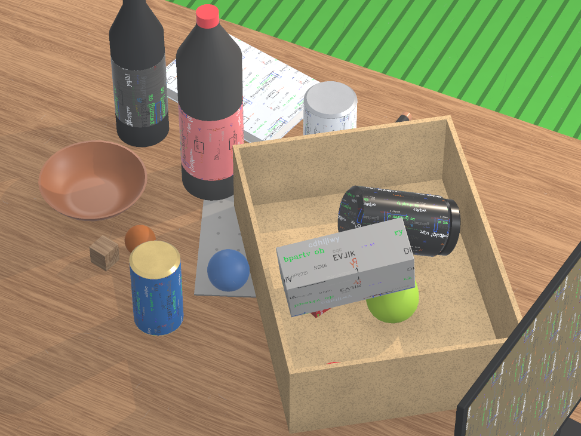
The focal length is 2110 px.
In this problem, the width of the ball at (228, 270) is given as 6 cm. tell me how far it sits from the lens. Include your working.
True size: about 6.0 cm, as given
Endpoints: (207, 270), (249, 270)
Size in the image = 249 - 207 = 42 px
Distance = focal length * true size / size in the image = 2110 * 6.0 / 42 = 301.4 cm
